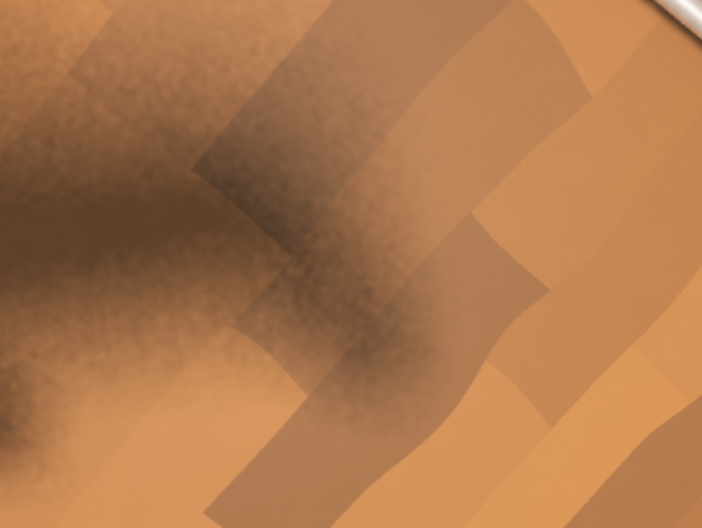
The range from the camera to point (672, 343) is 24.4 centimeters.
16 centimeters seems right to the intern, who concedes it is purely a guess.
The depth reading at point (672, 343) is 24.4 centimeters.
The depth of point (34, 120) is 18.8 centimeters.
